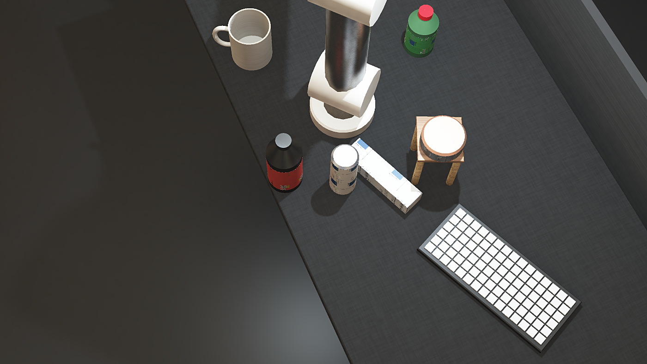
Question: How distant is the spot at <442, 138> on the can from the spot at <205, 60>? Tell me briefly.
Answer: Straight line: 120 centimeters.

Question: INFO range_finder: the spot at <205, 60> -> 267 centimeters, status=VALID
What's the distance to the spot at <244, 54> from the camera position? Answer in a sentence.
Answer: The depth is 183 centimeters.

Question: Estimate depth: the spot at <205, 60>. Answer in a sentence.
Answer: No need to estimate: it's 267 centimeters.

